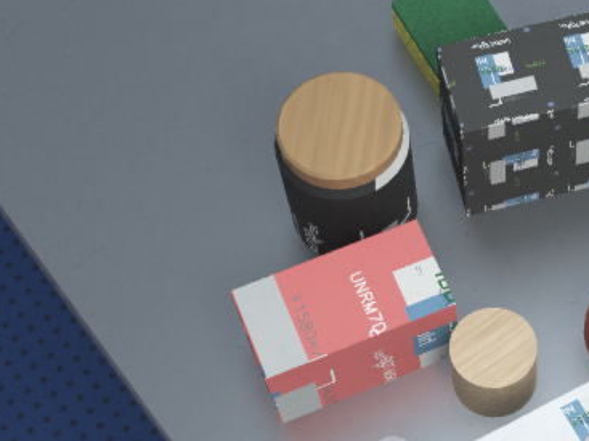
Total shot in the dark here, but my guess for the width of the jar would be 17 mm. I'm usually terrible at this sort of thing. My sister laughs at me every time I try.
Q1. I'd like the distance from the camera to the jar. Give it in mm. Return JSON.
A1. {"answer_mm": 985}

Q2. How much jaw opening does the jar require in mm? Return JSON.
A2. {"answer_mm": 79}

